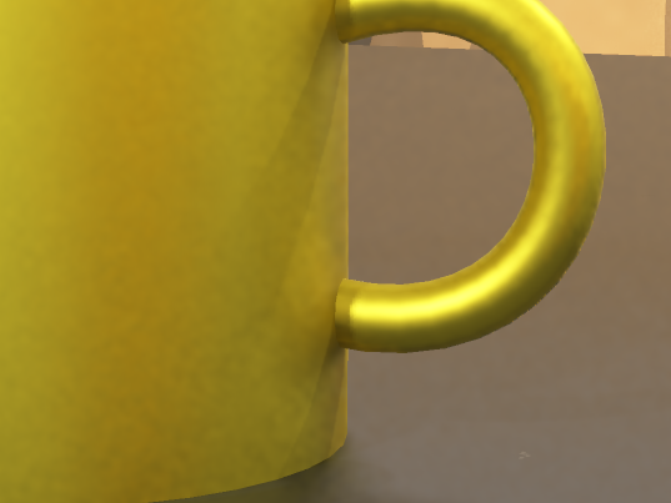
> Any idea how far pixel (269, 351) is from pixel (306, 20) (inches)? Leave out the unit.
2
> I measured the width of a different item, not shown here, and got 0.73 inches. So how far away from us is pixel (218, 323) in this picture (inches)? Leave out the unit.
15
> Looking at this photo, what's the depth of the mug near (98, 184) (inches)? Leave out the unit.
15
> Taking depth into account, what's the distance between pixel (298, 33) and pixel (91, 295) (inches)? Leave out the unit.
2
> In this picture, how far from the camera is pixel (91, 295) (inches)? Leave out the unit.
15
